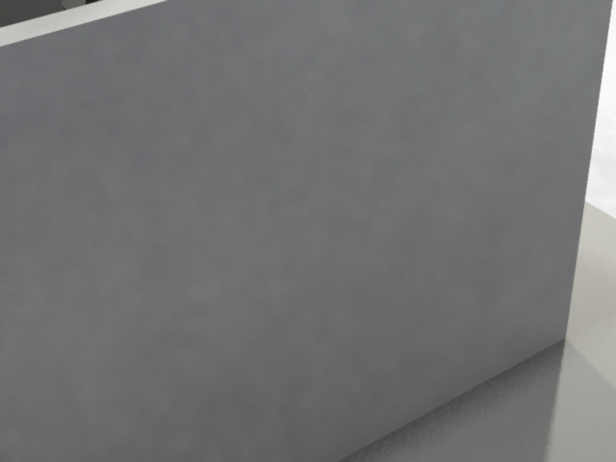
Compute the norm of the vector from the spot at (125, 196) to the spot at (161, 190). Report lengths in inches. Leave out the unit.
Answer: 0.5
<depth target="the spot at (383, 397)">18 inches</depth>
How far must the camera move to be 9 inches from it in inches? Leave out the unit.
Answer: 9
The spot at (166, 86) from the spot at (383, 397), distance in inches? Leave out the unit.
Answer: 7.5
